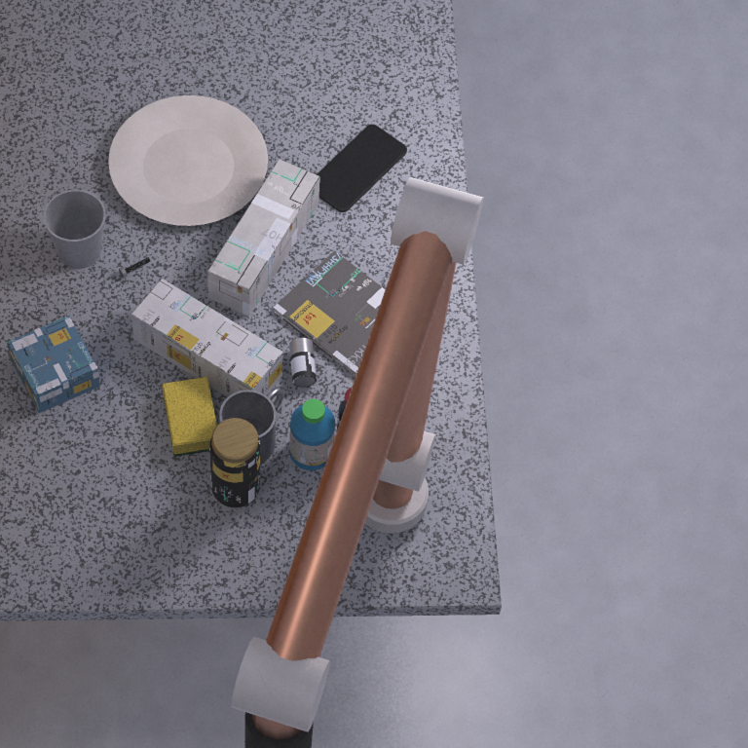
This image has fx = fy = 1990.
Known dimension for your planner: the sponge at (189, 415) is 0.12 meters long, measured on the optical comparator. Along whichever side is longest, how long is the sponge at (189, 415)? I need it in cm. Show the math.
Actual size = 12.0 cm (from the question)
There's nothing to calculate: the length is 12.0 cm.
